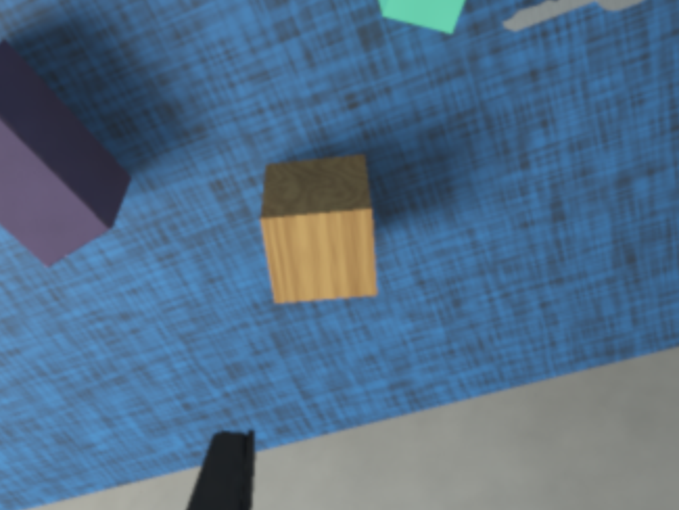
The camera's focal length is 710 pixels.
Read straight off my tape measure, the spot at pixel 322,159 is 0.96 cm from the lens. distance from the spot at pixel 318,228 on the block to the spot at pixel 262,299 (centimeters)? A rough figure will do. 8 cm
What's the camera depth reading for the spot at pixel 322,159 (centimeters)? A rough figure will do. 0.96 cm can't be right. It looks like about 28 cm.
